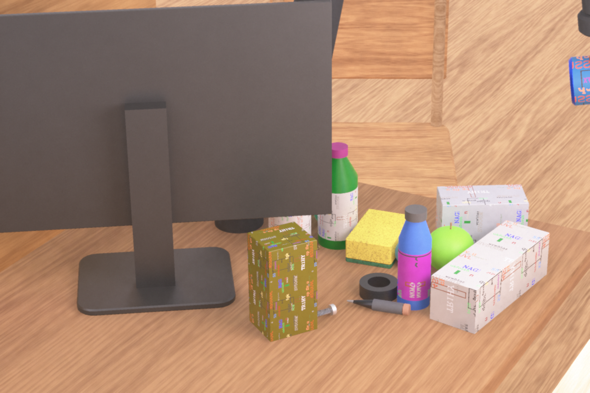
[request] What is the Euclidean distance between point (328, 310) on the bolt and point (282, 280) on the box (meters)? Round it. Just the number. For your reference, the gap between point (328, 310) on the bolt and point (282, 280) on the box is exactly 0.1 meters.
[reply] 0.1
